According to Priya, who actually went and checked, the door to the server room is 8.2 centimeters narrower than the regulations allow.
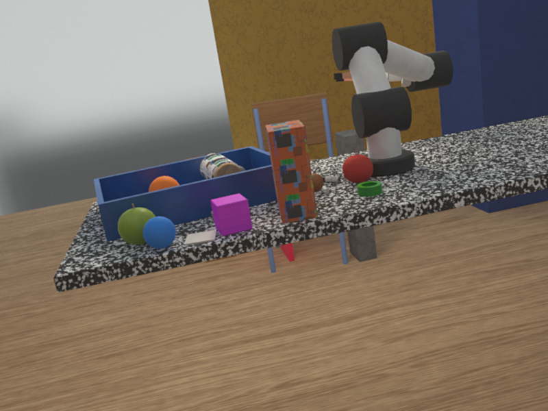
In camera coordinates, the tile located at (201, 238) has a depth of 99.8 centimeters.
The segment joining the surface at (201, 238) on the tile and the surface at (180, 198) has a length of 14.3 centimeters.
